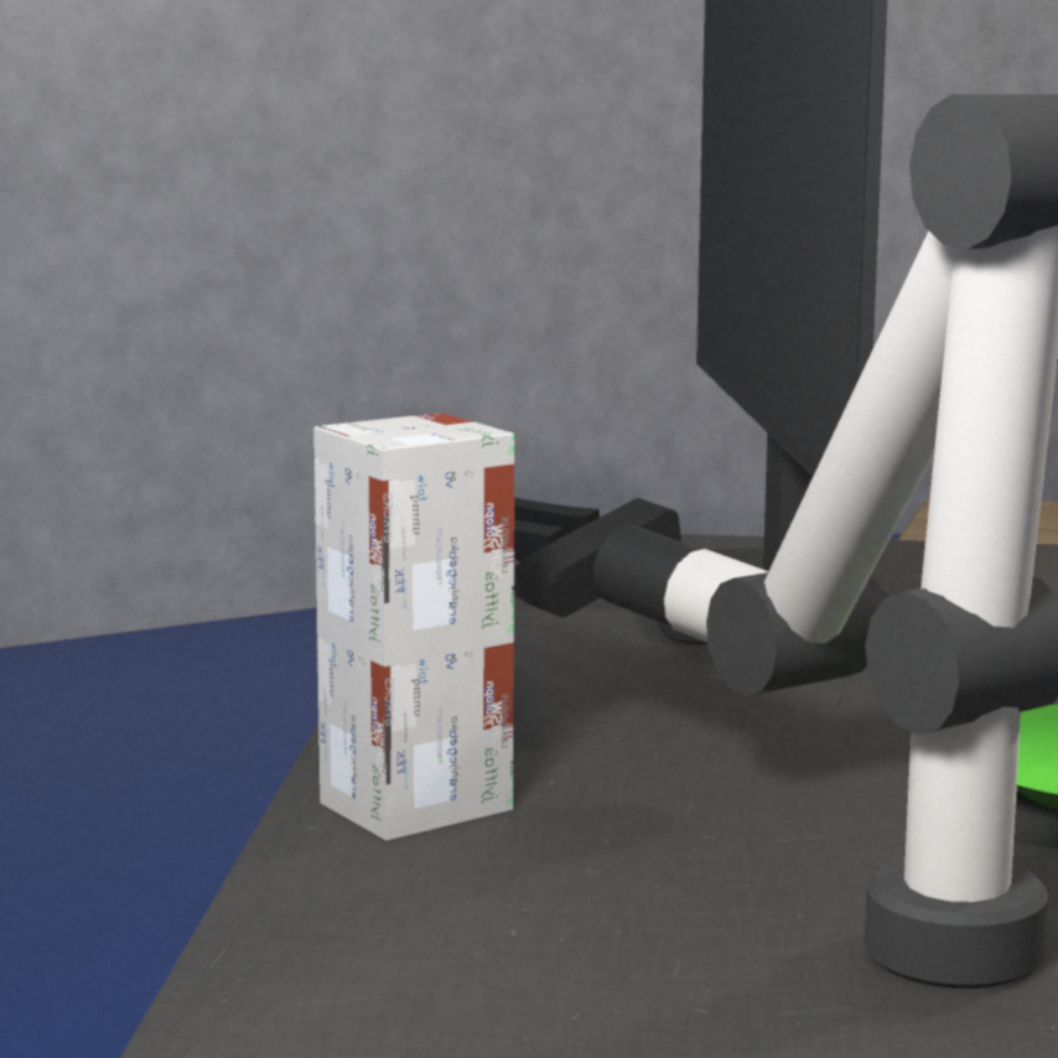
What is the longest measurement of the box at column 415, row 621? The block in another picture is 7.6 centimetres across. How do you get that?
Depth ≈ 113.7 cm
Edges: (413, 417), (420, 832)
Size in pixels = √((420 - 413)² + (832 - 417)²) = 415 px
Focal length ≈ 2270 px
Physical size = depth · size in pixels / focal length = 113.7 · 415 / 2270 = 20.8 cm
